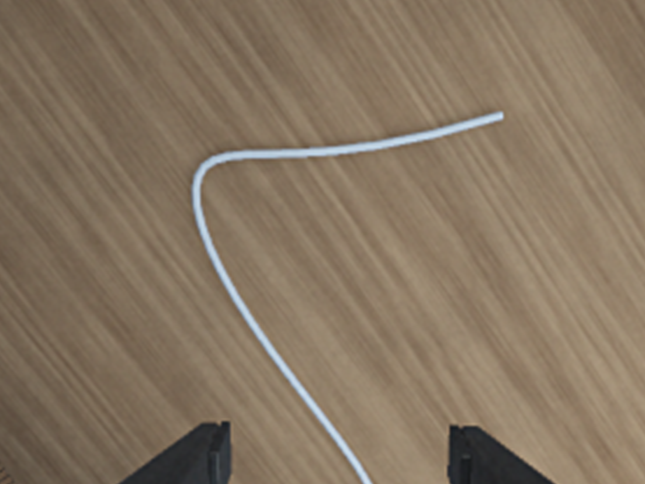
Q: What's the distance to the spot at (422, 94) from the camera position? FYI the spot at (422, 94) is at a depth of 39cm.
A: Based on your figure, 39cm.
